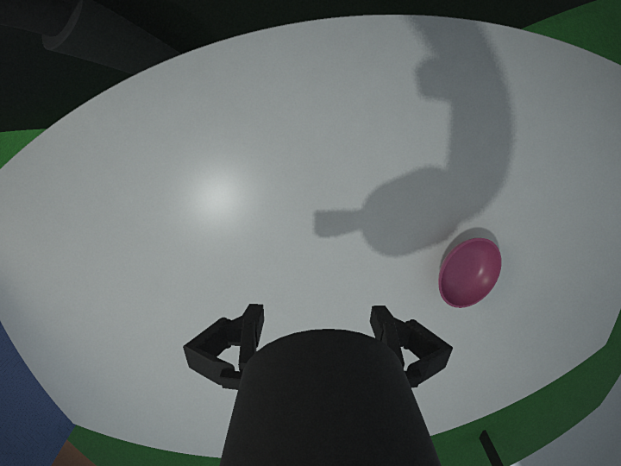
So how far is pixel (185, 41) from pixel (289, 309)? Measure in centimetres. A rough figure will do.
Around 67 cm
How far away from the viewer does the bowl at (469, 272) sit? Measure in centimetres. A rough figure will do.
Around 30 cm
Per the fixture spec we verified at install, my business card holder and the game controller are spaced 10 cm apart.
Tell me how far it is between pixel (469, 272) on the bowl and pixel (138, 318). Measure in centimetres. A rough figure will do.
Around 45 cm
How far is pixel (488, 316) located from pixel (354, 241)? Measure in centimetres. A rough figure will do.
Around 25 cm
